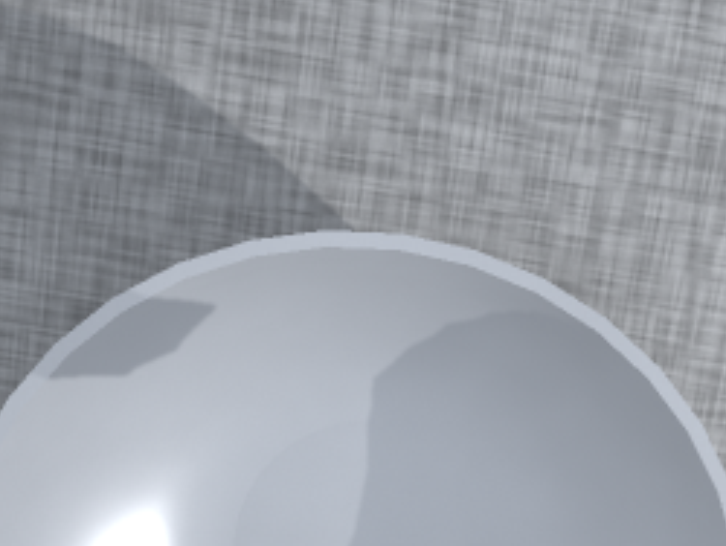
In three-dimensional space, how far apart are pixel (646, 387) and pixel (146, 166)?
around 0.122 m
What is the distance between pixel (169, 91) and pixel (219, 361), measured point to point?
around 0.061 m
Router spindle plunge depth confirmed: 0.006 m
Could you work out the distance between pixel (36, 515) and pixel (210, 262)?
around 0.07 m
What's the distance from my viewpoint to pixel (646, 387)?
around 0.206 m
